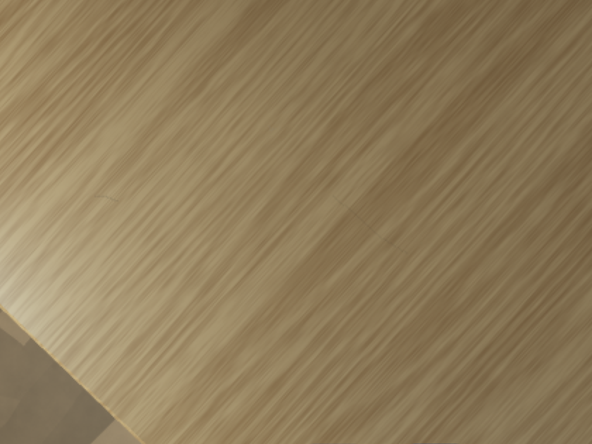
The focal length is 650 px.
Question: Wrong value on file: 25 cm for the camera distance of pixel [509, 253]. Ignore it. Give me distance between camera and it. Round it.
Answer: Close to 21 cm.

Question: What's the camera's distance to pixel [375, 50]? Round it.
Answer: Maybe 22 cm.

